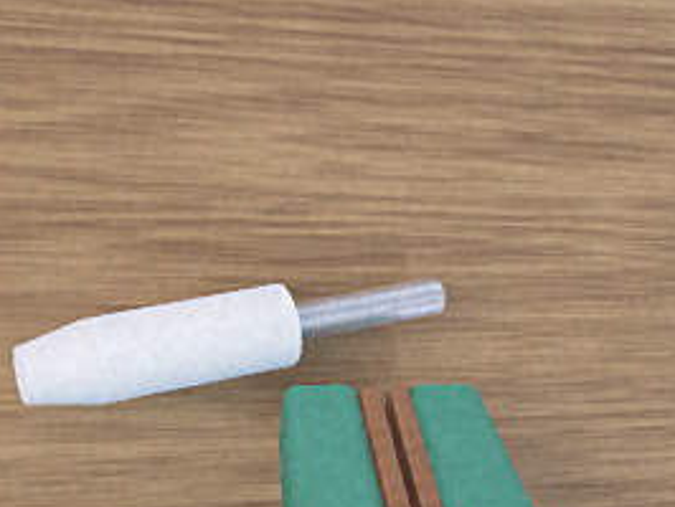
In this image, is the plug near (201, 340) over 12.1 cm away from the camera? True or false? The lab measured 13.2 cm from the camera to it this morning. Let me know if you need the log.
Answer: True
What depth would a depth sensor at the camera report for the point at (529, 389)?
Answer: 16.5 cm.
